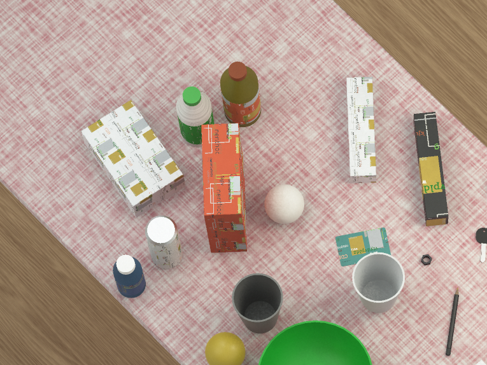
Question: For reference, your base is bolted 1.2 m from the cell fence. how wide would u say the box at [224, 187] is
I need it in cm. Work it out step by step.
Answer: Depth ≈ 453.0 cm
Edges: (203, 188), (244, 187)
Size in pixels = √((244 − 203)² + (188 − 187)²) = 41 px
Focal length ≈ 2800 px
Real size = depth × size in pixels ÷ focal length = 453.0 × 41 ÷ 2800 = 6.6 cm
